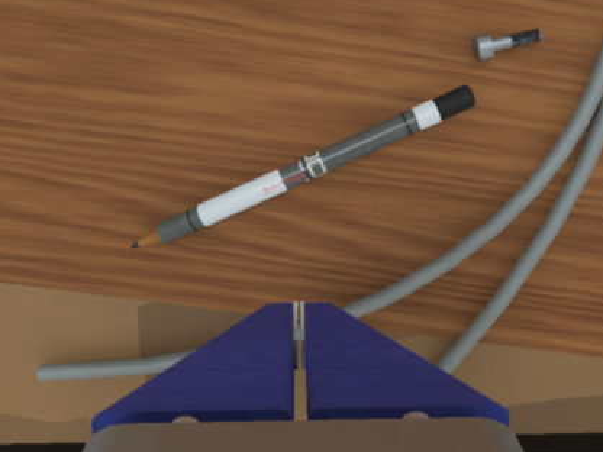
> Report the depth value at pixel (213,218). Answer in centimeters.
Approximately 24.9 centimetres.
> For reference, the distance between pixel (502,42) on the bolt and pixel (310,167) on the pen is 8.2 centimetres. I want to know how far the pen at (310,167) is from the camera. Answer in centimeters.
Approximately 24.3 centimetres.
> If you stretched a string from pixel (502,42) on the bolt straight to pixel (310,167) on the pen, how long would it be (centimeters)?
8.2 centimetres.
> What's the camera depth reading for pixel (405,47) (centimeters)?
Approximately 23.7 centimetres.
